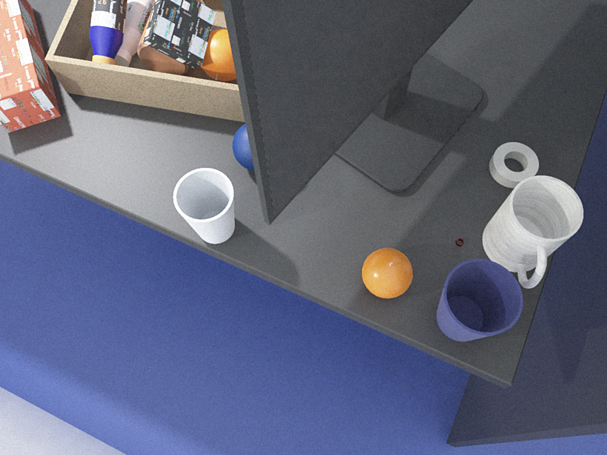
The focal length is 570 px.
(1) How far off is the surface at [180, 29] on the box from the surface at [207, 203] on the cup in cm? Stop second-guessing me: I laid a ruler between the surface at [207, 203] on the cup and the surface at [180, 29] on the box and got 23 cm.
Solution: 23
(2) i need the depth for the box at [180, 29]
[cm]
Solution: 74
